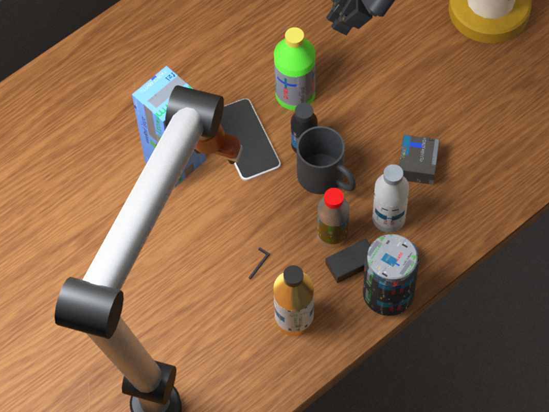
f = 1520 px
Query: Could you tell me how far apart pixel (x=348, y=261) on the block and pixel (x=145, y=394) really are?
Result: Roughly 0.42m
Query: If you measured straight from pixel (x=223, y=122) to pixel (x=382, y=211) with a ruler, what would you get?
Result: Roughly 0.33m
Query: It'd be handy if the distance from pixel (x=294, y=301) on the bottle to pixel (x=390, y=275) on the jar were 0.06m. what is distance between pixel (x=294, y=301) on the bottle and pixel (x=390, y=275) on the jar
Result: Roughly 0.15m
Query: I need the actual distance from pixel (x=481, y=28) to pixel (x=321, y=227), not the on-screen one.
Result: Roughly 0.48m
